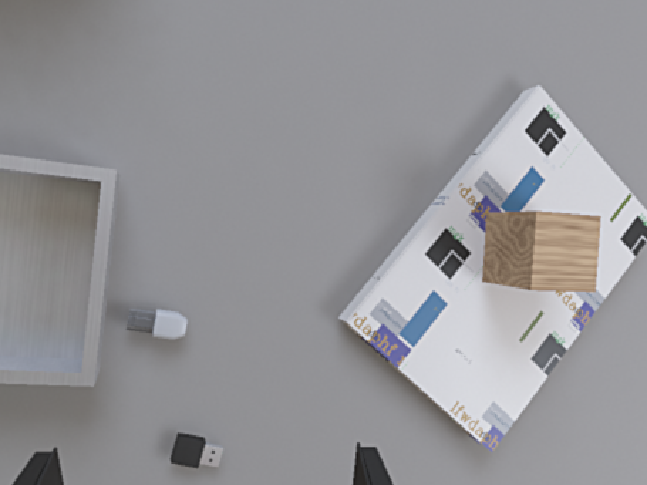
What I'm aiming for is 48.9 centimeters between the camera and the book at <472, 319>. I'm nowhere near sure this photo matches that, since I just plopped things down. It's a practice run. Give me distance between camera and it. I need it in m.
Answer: about 0.357 metres
